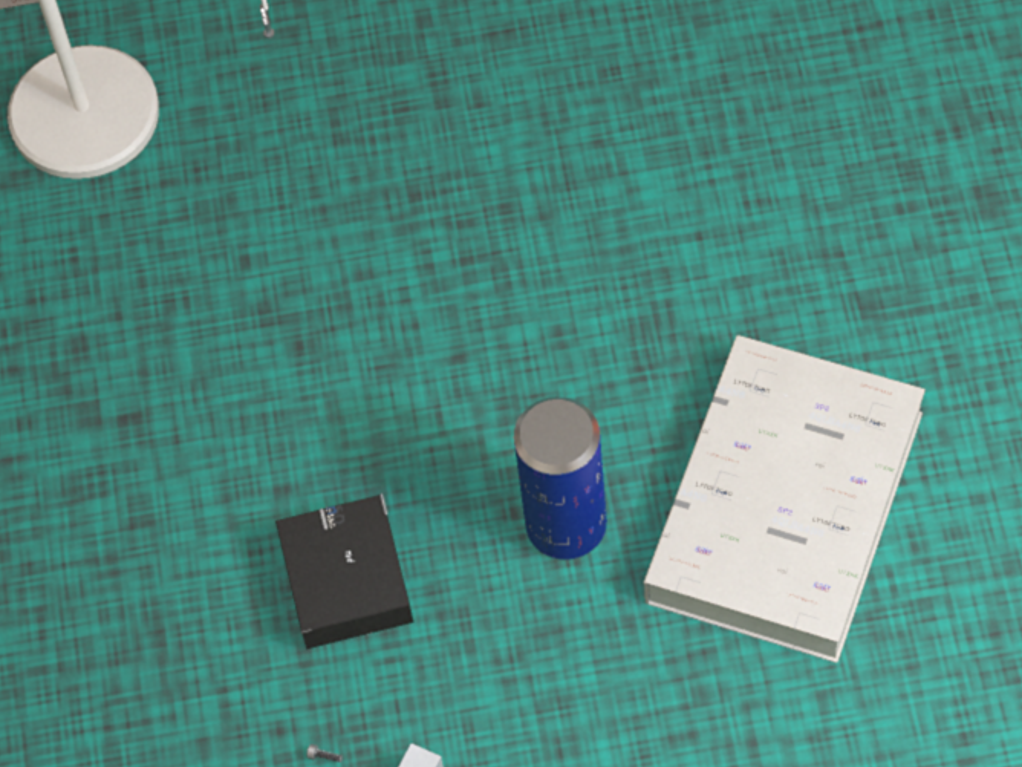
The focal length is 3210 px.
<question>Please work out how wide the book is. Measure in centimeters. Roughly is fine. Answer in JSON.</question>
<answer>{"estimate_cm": 13}</answer>
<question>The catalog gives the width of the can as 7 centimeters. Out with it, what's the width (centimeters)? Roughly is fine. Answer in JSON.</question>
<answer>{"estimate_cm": 7}</answer>
